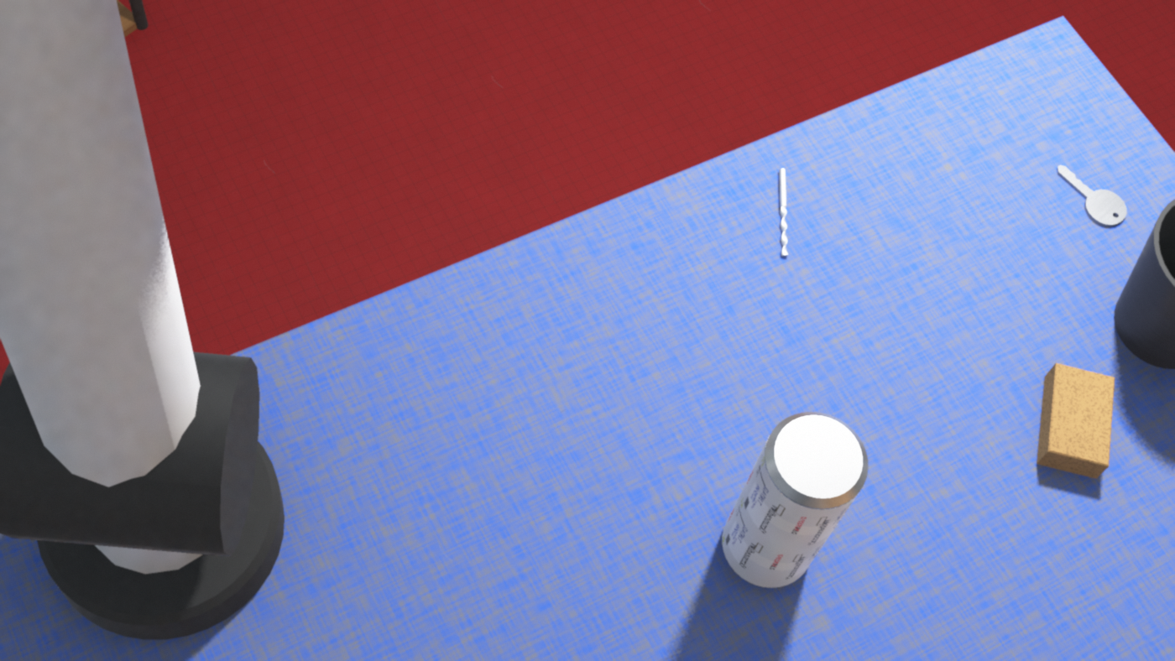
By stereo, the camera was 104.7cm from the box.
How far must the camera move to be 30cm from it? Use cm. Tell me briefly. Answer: Going by the figure you gave, it's 74.7cm.
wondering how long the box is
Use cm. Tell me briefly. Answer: The true length of the box, not its pixel size, is 7.5cm.
